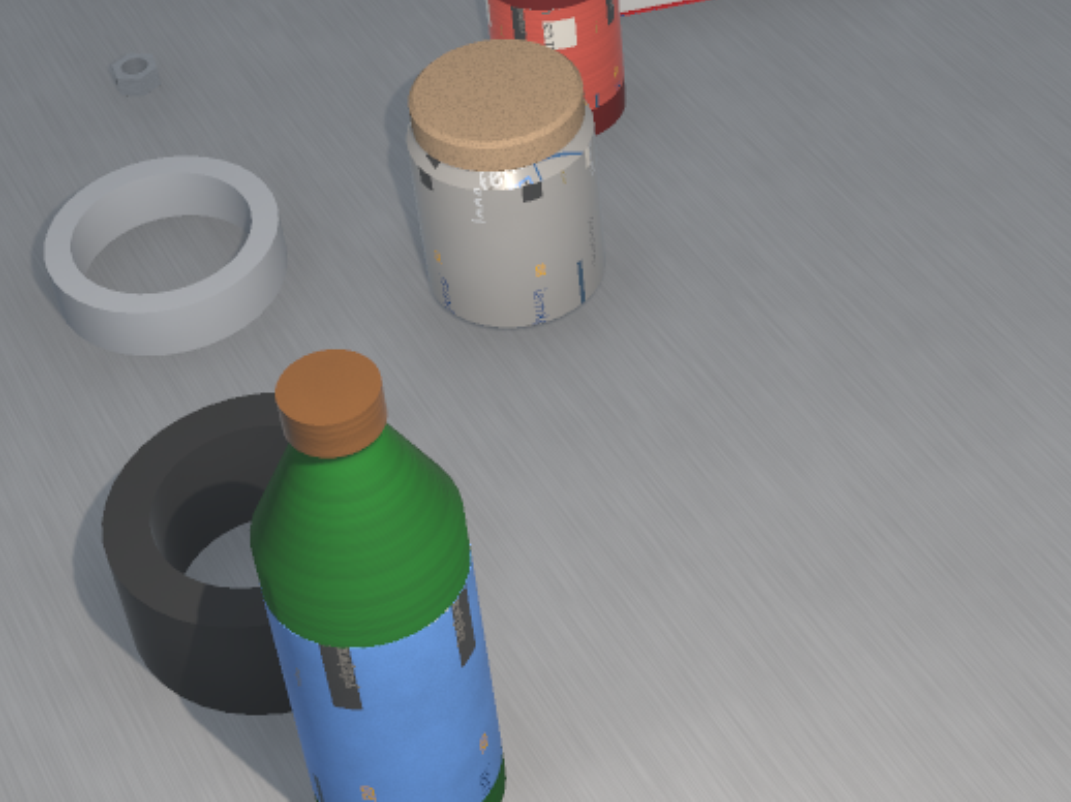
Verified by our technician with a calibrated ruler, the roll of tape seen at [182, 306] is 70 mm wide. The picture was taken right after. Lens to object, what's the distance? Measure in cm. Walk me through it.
Real span = 7.0 cm (from the question)
Opposite edges: (53, 290), (281, 220)
Span in pixels = sqrt((281 - 53)^2 + (290 - 220)^2) = 239 px
Focal length ≈ 2300 px
Distance = focal length * real span / span in pixels = 2300 * 7.0 / 239 = 67.4 cm
